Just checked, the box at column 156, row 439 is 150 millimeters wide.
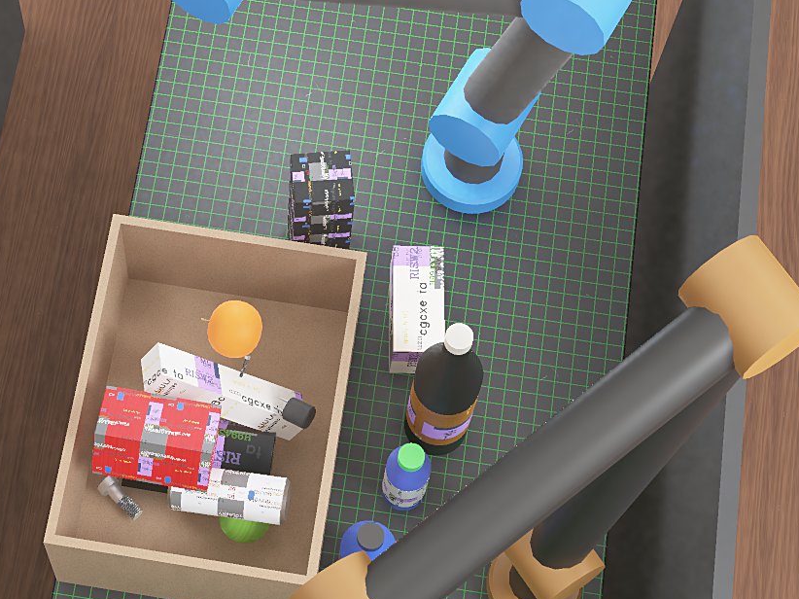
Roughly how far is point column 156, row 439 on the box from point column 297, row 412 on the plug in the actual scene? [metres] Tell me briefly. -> I get 0.21 m.
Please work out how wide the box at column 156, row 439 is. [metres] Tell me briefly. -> 0.15 m wide.
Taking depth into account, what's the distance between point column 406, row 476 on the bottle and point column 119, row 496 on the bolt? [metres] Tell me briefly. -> I get 0.39 m.
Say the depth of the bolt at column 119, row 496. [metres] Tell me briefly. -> 2.66 m from the camera.
